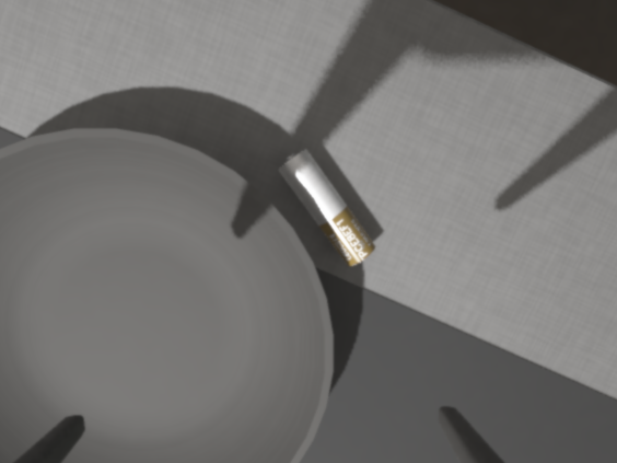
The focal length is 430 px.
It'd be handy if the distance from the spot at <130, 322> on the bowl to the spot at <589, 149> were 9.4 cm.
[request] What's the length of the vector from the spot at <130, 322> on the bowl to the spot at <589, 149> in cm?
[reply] 21 cm.
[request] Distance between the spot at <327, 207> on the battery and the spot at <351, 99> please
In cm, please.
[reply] 4.7 cm.
